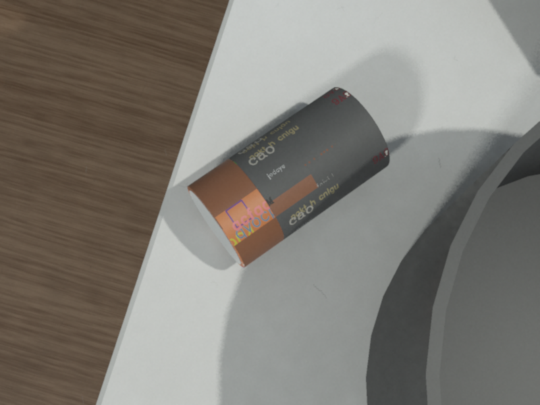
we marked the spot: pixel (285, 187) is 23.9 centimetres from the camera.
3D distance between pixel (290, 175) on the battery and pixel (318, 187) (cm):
1
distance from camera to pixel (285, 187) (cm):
23.9
